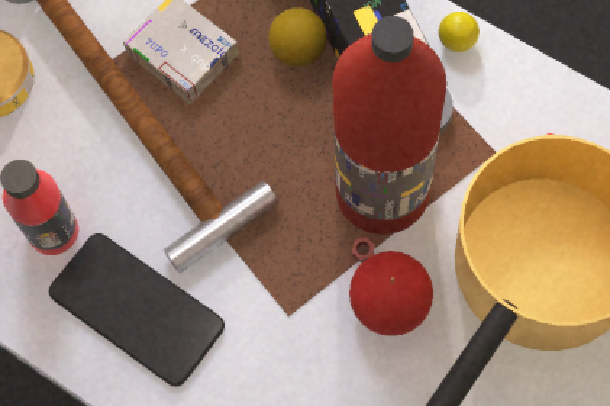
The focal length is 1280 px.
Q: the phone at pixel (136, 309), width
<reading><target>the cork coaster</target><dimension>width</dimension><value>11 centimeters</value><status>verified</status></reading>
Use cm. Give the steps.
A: Distance from the camera ≈ 114.1 cm
Opposite edges: (111, 342), (160, 276)
Apparent span = √((160 - 111)² + (342 - 276)²) = 82 px
True span = distance from the camera · apparent span / focal length = 114.1 · 82 / 1280 = 7.3 cm
